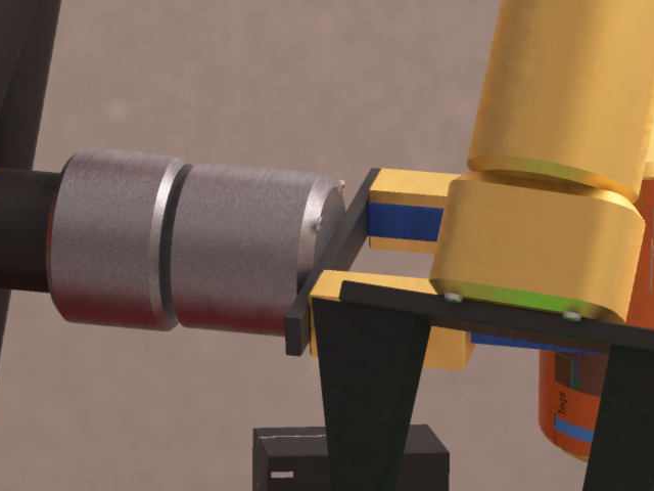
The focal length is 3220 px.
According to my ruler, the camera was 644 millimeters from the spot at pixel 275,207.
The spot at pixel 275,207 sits 644 millimeters from the camera.
